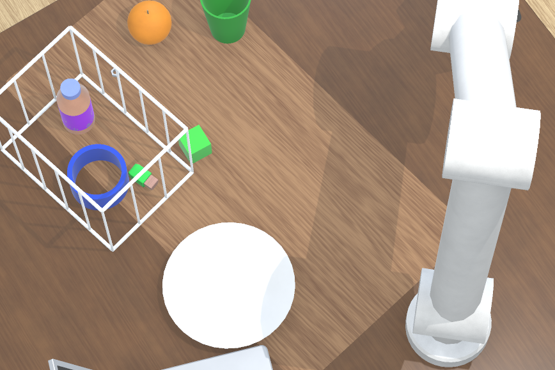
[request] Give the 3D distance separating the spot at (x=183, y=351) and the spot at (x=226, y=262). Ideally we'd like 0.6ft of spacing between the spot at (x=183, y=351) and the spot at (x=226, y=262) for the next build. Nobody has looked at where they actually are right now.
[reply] Roughly 0.5ft.
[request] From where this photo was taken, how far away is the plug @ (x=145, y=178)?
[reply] Roughly 9.5ft.
